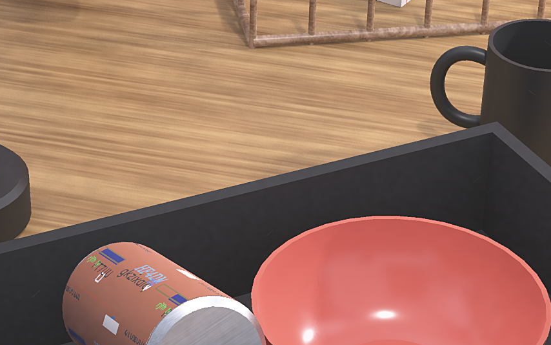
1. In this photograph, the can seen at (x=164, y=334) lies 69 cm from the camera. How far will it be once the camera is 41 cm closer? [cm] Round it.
28 cm
